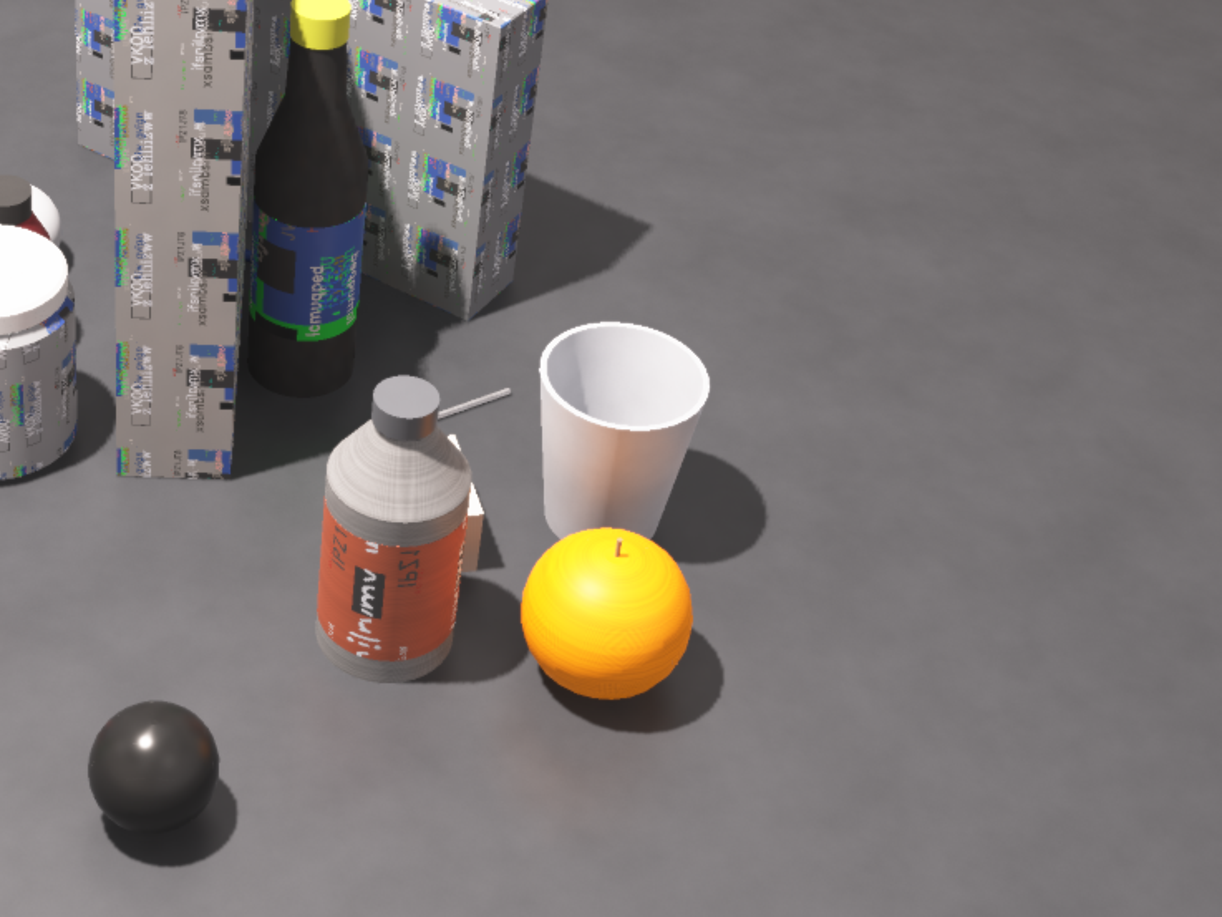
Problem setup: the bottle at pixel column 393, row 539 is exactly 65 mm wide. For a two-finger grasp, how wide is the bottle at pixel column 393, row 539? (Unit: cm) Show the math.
Actual span = 6.5 cm (given)
There's nothing to calculate: the width is 6.5 cm.
